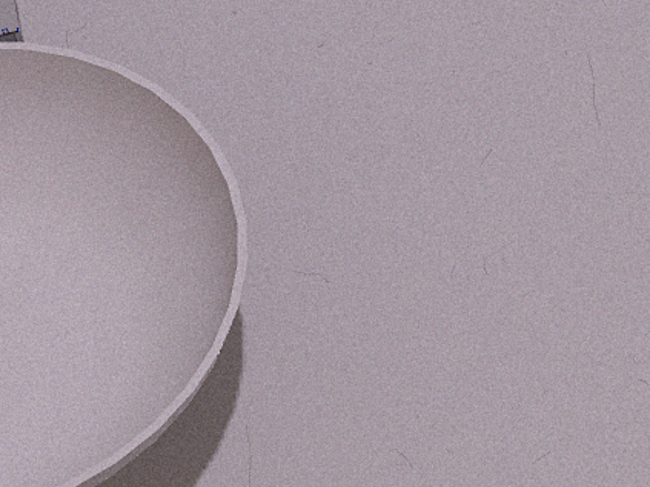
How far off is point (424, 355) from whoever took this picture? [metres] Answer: 1.27
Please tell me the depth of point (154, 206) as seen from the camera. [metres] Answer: 1.3
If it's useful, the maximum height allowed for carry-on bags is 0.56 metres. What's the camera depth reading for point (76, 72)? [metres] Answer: 1.31
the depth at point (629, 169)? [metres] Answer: 1.3
